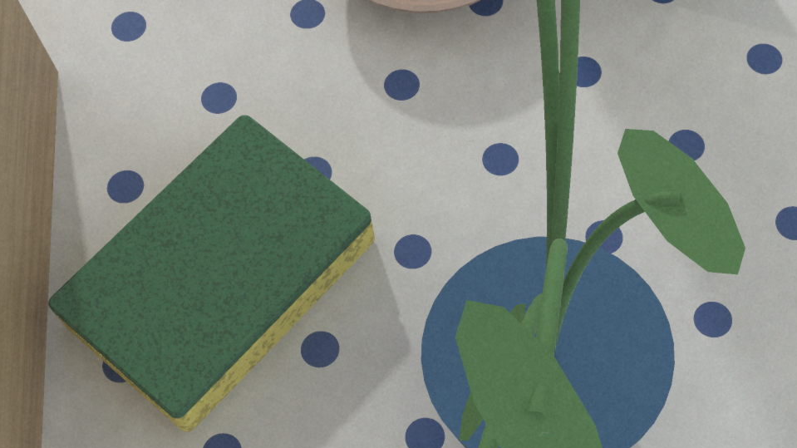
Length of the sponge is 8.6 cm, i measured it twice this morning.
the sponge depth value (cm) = 40.8
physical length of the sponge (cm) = 8.6
